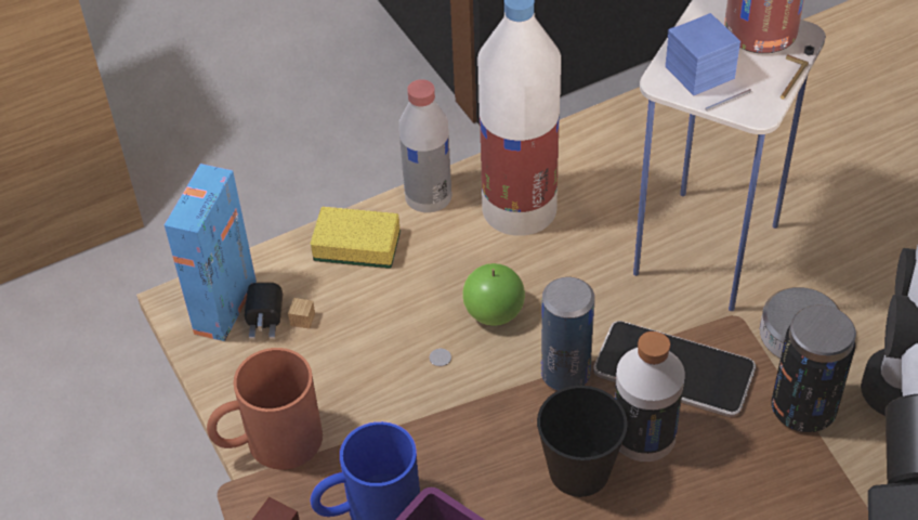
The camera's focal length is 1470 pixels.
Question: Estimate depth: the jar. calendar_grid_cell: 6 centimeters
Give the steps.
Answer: True size ≈ 6.6 cm
Edge pixels: (779, 360), (846, 376)
Size in the image = √((846 - 779)² + (376 - 360)²) = 69 px
Depth = focal length × true size / size in the image = 1470 × 6.6 / 69 = 140.6 cm
